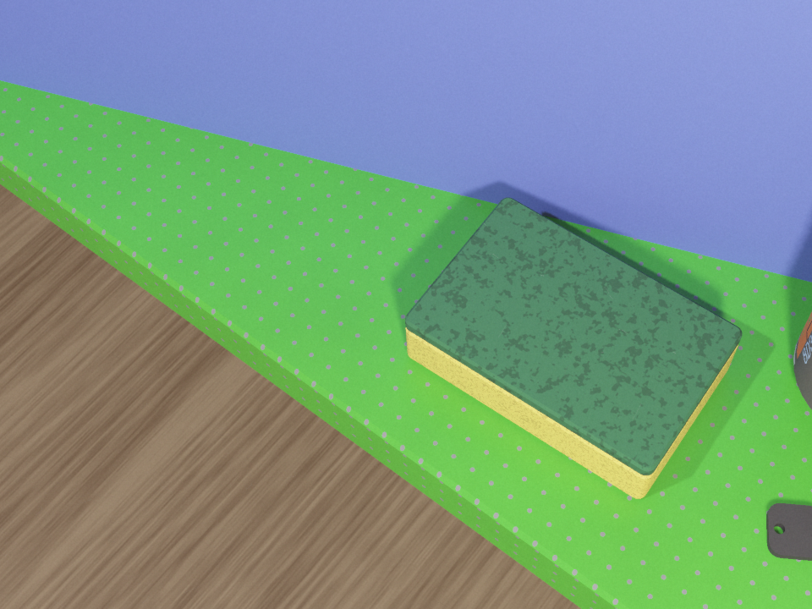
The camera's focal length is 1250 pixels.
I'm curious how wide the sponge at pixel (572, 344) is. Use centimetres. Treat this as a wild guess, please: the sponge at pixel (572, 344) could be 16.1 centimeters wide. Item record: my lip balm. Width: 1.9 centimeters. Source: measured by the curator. 7.3
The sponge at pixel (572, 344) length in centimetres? 10.8
